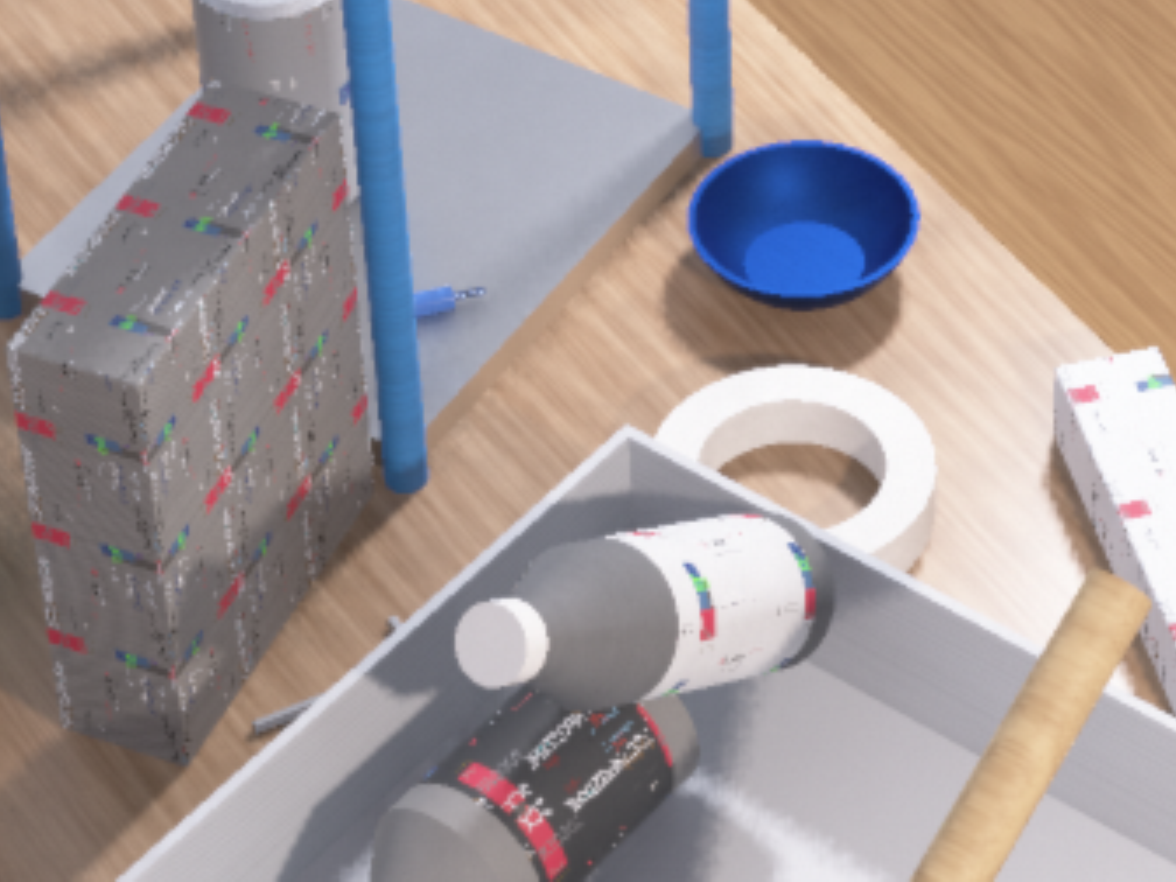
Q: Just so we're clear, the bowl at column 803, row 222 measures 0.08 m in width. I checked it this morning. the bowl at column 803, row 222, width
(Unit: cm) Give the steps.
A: Actual span ≈ 8.0 cm (from the question)
Answer: 8.0 cm
